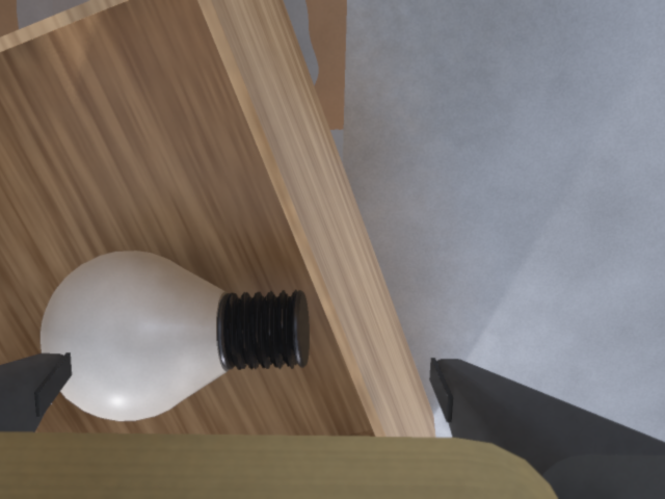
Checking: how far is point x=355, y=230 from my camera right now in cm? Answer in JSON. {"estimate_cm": 23}
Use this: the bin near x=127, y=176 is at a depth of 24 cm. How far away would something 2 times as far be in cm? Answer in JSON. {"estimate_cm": 48}
